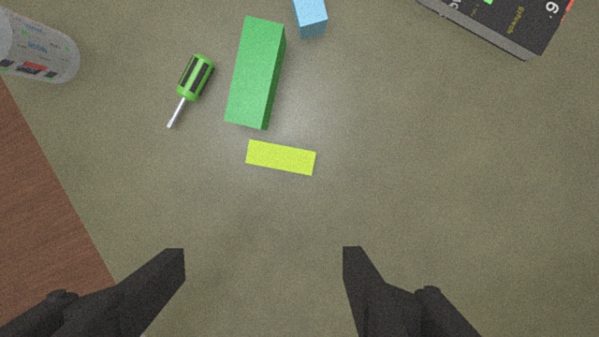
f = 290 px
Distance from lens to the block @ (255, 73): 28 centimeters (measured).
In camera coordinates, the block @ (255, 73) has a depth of 28 centimeters.
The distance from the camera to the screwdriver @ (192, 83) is 31.5 centimeters.
